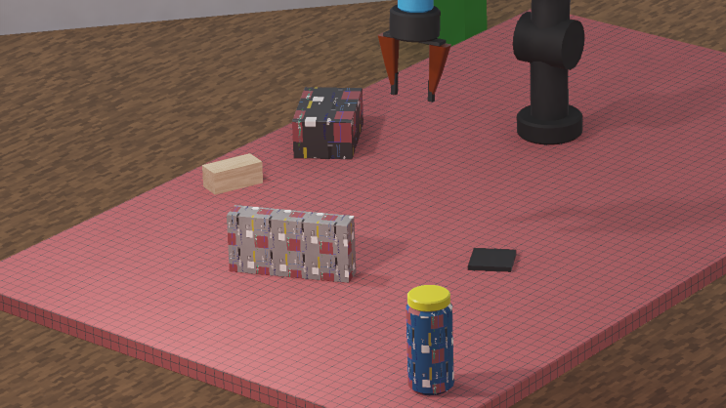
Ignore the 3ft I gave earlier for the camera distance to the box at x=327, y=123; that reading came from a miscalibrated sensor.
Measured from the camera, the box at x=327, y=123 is 18ft away.
